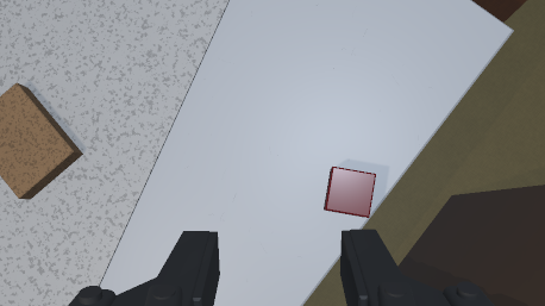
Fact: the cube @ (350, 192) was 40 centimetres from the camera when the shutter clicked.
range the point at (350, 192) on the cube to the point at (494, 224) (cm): 51.4
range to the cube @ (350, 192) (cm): 40
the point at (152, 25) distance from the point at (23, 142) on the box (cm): 15.3
